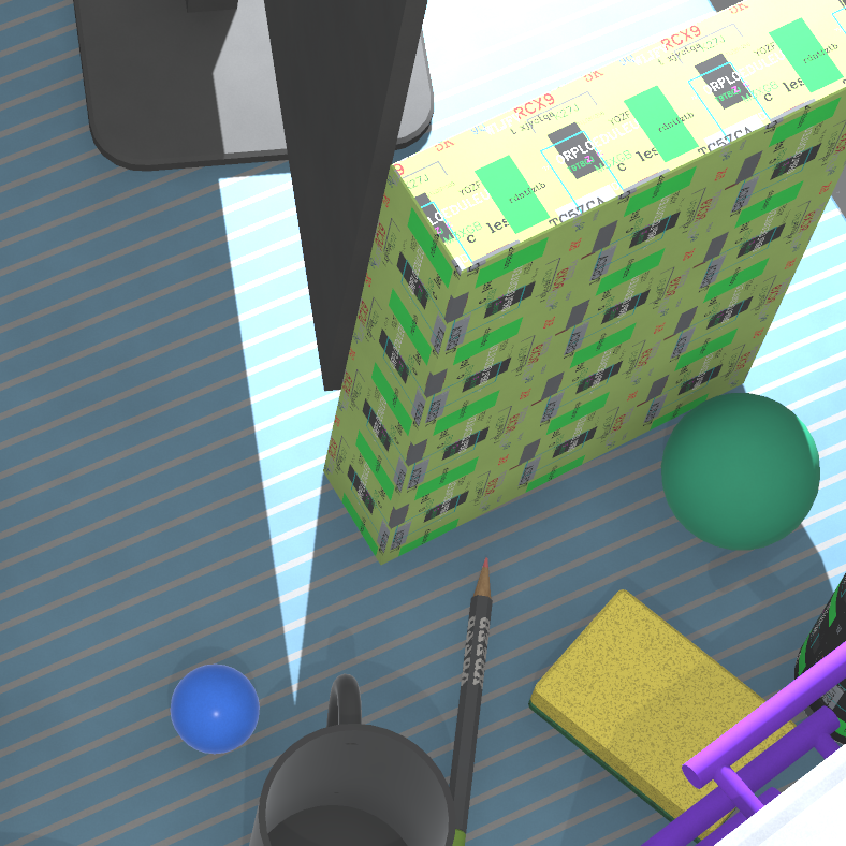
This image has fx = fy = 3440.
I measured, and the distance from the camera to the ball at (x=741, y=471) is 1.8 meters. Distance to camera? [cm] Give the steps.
Distance from the camera ~ 180.0 cm (as stated)
There's nothing to calculate: the depth is 180.0 cm.
